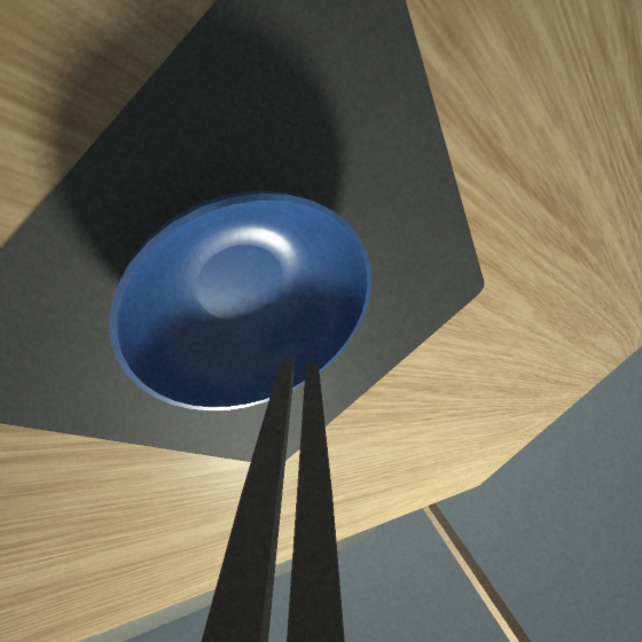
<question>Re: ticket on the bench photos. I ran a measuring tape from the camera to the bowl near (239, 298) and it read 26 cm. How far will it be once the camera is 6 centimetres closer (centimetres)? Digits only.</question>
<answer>20</answer>
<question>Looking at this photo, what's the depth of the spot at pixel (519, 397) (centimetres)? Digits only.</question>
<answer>88.5</answer>
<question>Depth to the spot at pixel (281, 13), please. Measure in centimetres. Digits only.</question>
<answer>16.8</answer>
